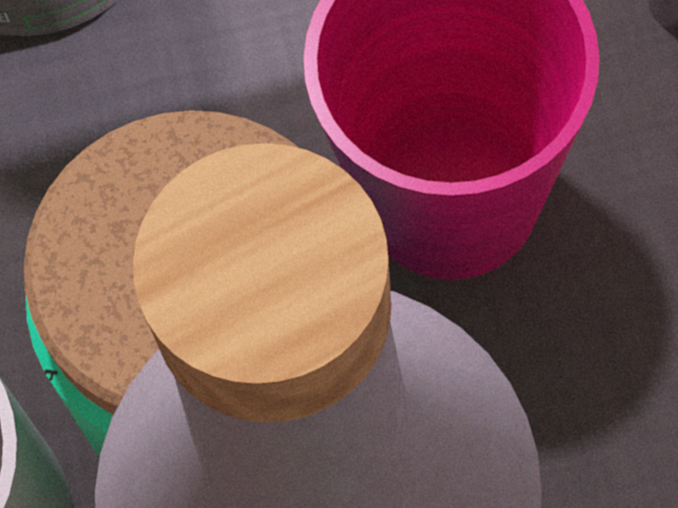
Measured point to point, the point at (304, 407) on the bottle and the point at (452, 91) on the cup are 12.4 inches apart.
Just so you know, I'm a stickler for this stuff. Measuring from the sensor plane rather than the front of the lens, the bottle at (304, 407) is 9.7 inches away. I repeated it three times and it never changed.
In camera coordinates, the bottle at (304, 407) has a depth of 9.7 inches.
